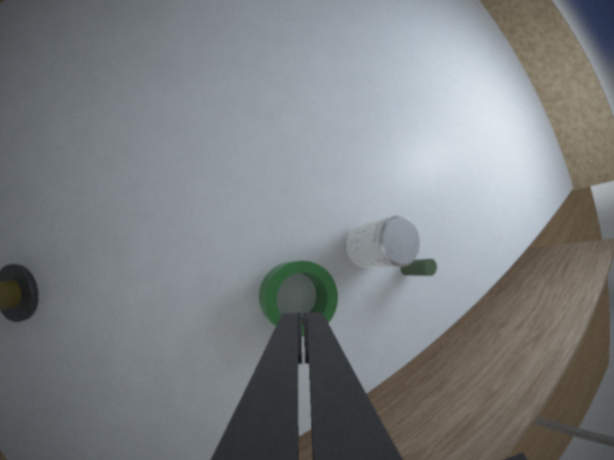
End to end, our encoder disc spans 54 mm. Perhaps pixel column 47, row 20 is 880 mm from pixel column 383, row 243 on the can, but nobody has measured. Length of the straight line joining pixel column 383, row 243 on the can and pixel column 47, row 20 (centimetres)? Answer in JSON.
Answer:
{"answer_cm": 80.1}
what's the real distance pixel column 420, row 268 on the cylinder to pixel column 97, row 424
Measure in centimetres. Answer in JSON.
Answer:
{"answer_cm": 60.1}
